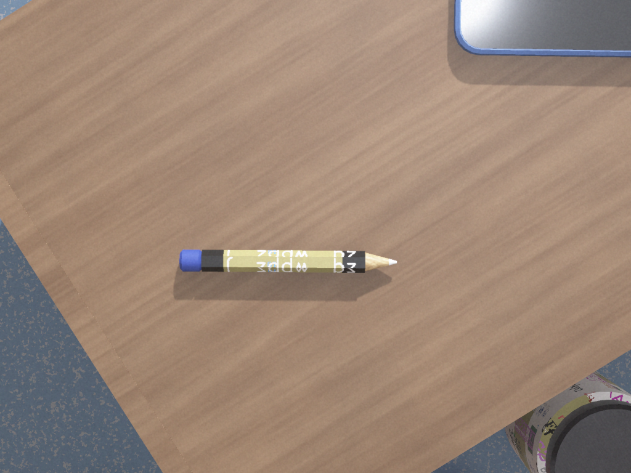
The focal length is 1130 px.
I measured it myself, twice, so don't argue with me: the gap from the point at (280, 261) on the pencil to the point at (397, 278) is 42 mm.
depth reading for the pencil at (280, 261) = 390 mm
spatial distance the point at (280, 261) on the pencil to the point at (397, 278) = 42 mm
